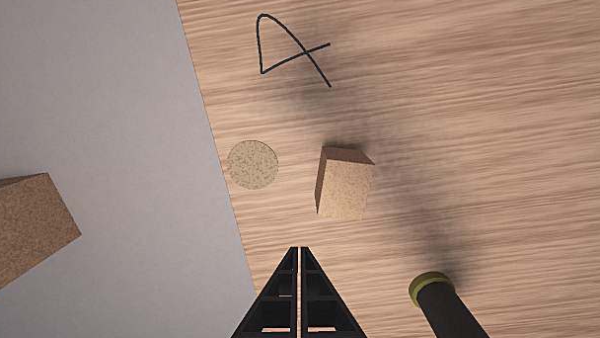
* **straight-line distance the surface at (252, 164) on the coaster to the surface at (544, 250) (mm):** 607
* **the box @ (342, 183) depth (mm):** 321
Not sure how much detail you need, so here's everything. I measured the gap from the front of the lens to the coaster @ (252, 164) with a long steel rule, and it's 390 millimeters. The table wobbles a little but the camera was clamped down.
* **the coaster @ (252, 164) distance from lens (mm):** 390
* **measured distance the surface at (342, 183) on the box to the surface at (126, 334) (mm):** 2238
